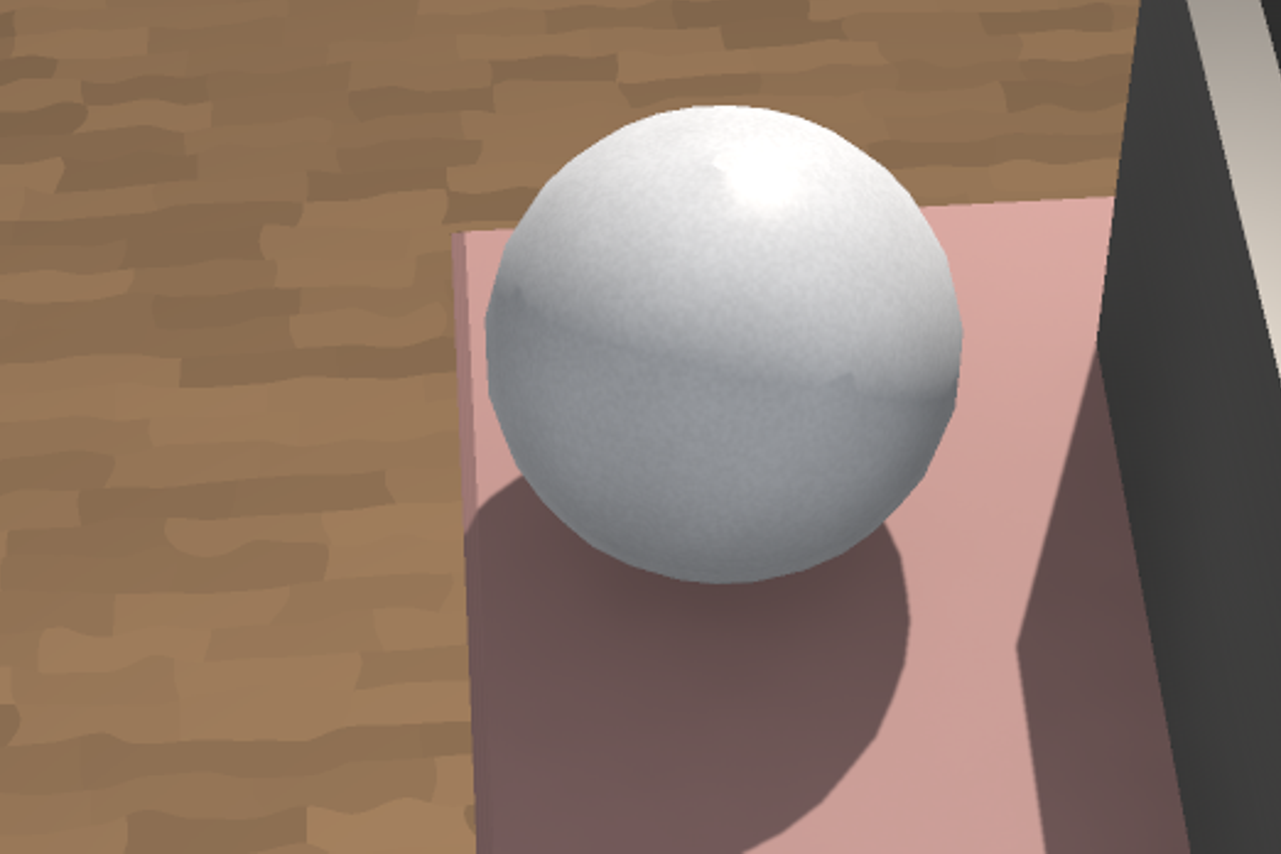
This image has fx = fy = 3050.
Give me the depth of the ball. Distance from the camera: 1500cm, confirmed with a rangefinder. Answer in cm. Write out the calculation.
1500cm can't be right, so I'll go by the picture.
Physical size ≈ 5.5 cm
Endpoints: (487, 344), (960, 344)
Size in pixels = 960 − 487 = 473 px
Distance from the camera = focal length × physical size ÷ size in pixels = 3050 × 5.5 ÷ 473 = 35.5 cm
